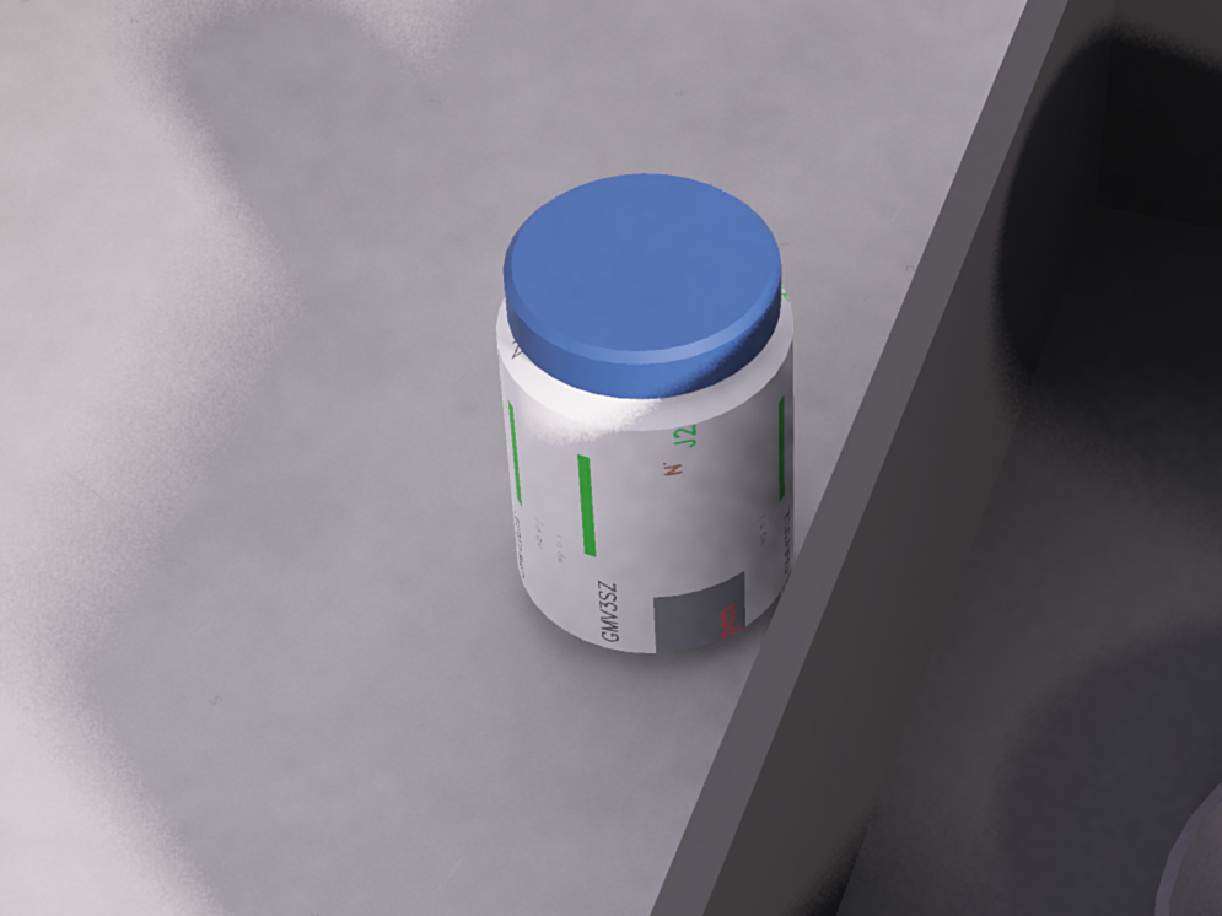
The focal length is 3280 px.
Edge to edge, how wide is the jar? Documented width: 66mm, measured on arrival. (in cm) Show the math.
Actual size = 6.6 cm (your figure)
So the width is 6.6 cm.
